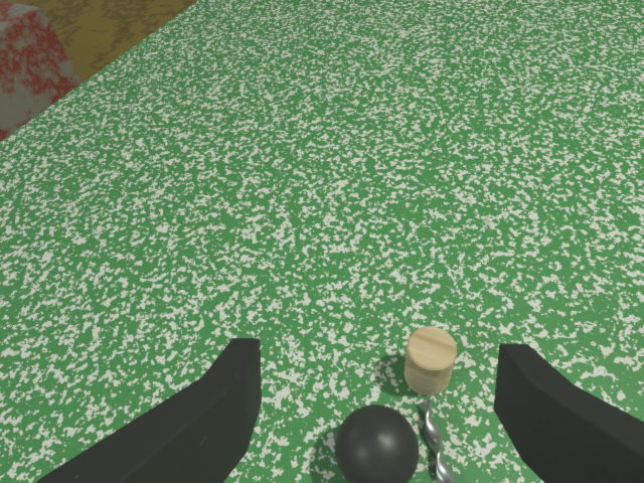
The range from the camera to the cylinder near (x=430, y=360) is 23.9 centimeters.
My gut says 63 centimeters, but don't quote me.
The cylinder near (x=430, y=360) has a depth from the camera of 23.9 centimeters.
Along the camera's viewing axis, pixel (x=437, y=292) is 30.3 centimeters out.
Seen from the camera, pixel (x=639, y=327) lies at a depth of 27.6 centimeters.
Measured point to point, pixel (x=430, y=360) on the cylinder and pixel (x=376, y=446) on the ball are 5.2 centimeters apart.
